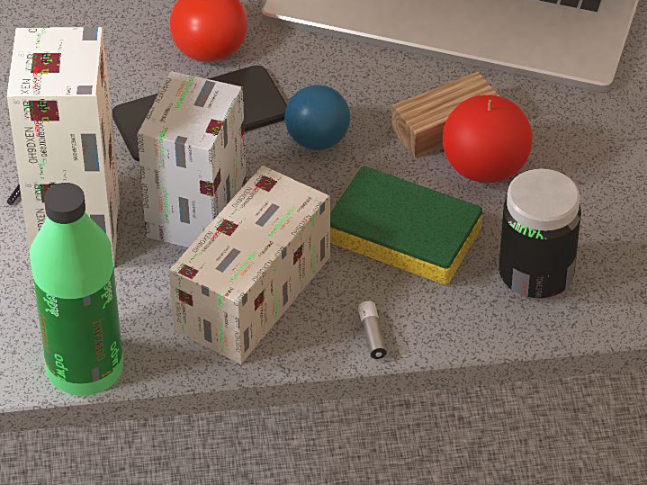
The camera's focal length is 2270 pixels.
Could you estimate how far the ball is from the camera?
1.94m
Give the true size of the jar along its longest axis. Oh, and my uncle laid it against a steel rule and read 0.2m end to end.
0.2m
